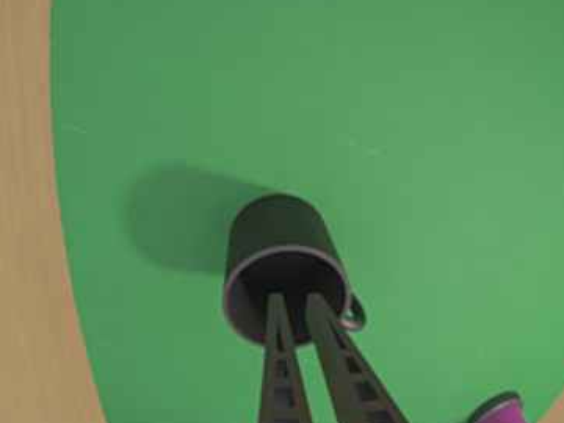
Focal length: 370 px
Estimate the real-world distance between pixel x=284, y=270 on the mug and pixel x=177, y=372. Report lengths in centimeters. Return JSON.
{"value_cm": 16.1}
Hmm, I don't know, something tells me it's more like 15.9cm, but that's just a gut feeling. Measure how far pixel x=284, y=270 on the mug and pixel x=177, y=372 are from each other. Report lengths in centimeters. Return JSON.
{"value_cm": 16.1}
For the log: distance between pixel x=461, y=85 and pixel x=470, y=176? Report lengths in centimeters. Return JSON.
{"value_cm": 7.4}
